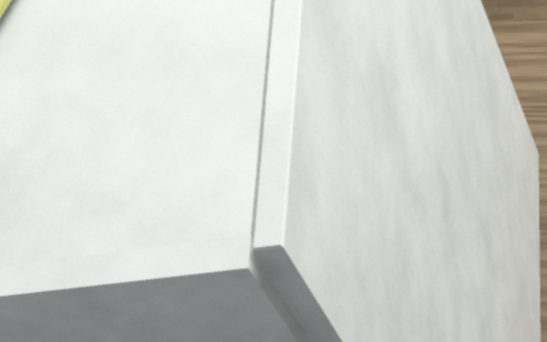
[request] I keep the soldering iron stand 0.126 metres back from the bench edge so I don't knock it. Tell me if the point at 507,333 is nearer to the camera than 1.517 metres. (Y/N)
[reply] Y.
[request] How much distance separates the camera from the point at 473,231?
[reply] ~1.125 metres.
